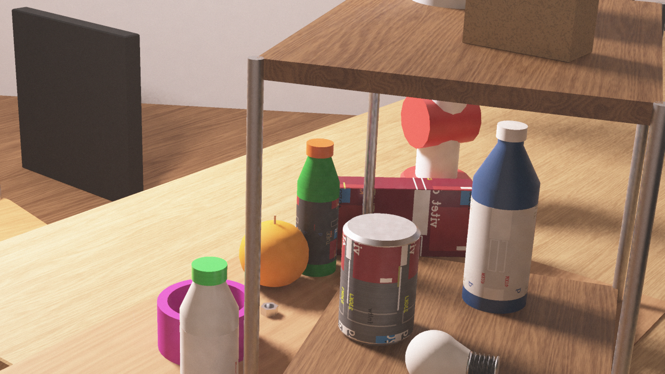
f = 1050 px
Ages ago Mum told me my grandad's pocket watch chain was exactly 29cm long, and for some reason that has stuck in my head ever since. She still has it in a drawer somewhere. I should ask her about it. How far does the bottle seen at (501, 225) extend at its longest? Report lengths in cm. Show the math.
Depth ~ 106.2 cm
Edge pixels: (492, 313), (513, 121)
Apparent size = sqrt((513 - 492)**2 + (313 - 121)**2) = 193 px
Real size = depth * apparent size / focal length = 106.2 * 193 / 1050 = 19.5 cm
